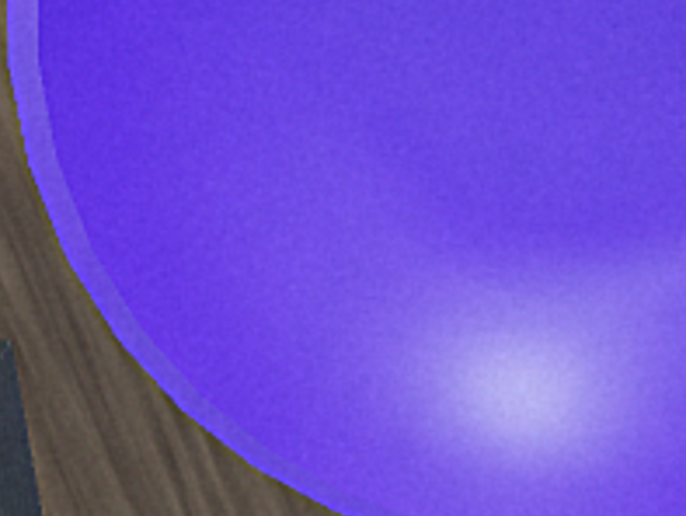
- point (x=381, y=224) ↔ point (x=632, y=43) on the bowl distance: 40 mm
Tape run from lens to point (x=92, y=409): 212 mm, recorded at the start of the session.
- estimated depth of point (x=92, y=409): 212 mm
